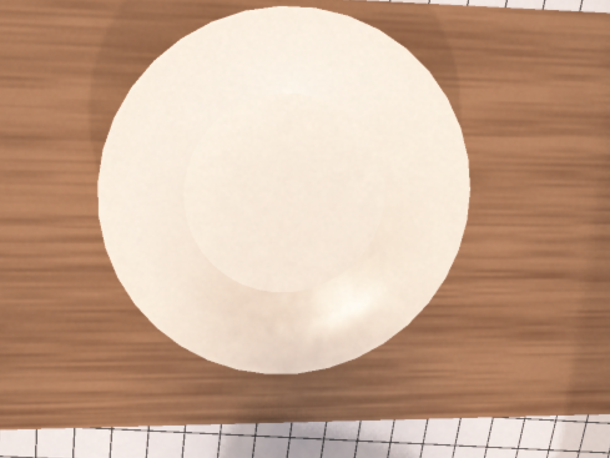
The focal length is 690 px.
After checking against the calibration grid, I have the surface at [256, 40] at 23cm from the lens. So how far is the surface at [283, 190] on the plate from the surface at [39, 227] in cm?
9
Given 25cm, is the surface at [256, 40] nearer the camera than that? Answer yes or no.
yes
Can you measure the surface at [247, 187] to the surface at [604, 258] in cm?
15
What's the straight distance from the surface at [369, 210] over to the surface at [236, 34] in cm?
8
